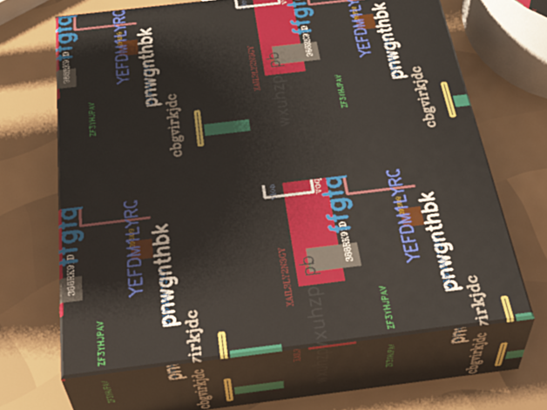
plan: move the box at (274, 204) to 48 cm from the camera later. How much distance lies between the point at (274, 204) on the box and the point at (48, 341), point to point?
8.6 cm

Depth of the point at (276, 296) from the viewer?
33.5 cm

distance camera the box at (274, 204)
35.4 cm

